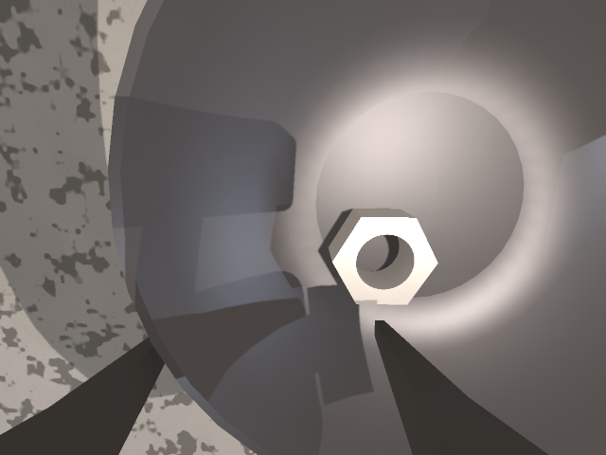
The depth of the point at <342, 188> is 11.6 centimeters.
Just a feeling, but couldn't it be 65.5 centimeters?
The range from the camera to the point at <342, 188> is 11.6 centimeters.
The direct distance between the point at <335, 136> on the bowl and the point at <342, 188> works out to 1.9 centimeters.
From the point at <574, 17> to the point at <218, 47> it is 10.6 centimeters.
